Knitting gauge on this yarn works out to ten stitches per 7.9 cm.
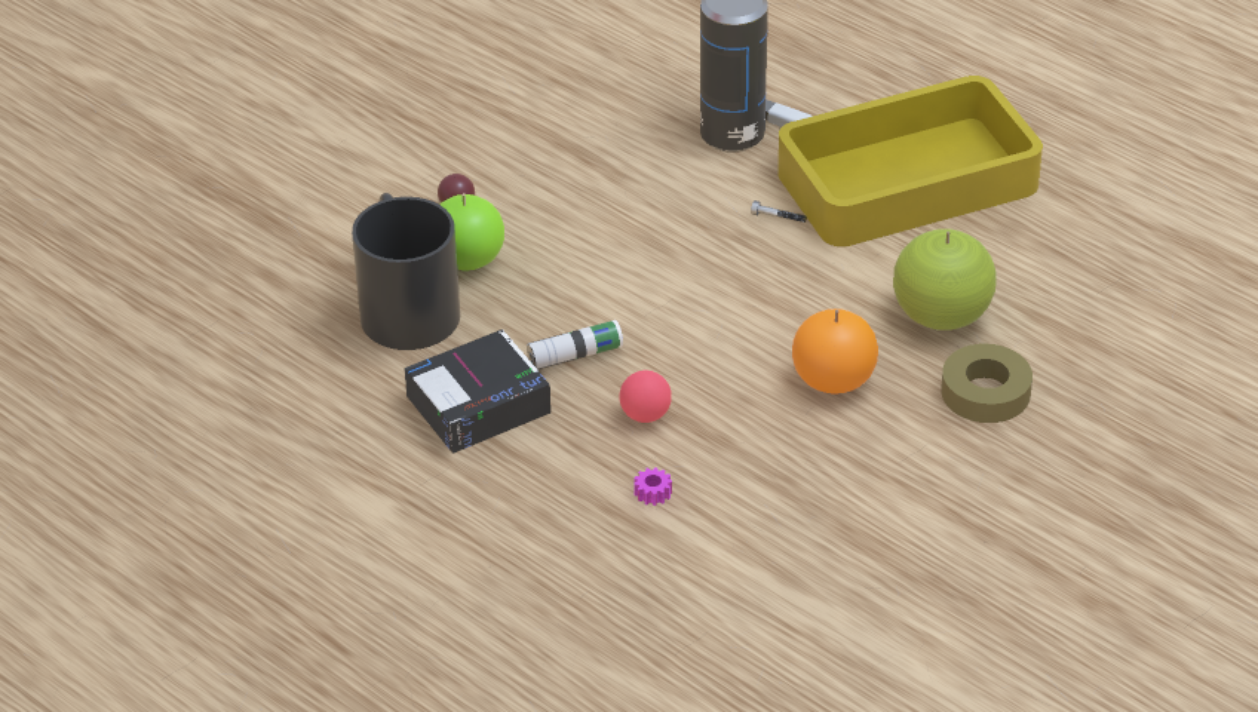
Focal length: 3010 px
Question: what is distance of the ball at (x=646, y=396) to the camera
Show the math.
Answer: Actual size ≈ 3.7 cm
Edge pixels: (620, 396), (671, 396)
Apparent size = 671 − 620 = 51 px
Depth = focal length × actual size / apparent size = 3010 × 3.7 / 51 = 218.4 cm
